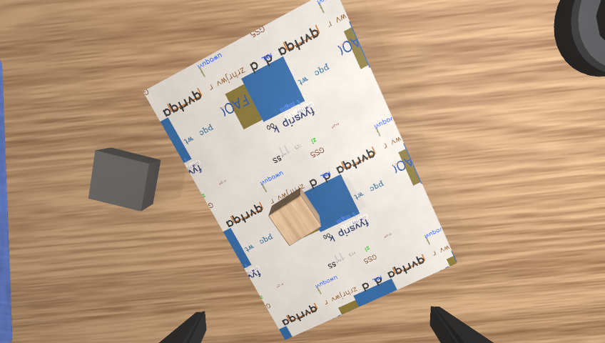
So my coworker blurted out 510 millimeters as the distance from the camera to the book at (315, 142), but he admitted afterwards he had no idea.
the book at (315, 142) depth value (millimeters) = 265
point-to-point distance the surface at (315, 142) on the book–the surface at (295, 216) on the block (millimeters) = 64
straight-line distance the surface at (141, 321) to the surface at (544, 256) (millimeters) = 386
